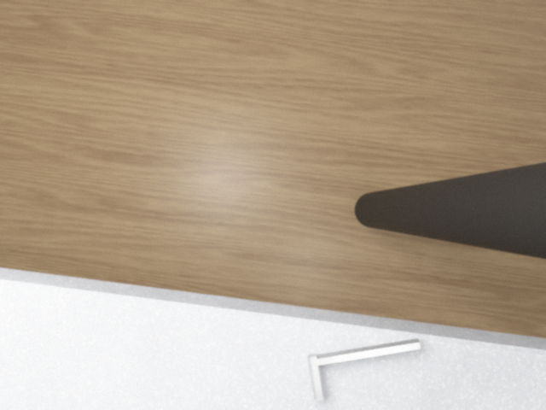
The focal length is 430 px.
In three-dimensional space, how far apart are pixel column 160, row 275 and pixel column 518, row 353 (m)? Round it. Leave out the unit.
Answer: 0.97
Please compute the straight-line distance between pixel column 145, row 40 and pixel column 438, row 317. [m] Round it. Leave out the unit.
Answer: 1.02
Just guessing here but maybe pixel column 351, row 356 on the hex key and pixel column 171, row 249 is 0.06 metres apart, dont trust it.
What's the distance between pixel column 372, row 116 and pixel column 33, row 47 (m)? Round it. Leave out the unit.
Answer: 0.87
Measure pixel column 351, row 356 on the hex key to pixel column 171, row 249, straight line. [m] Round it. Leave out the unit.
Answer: 0.94
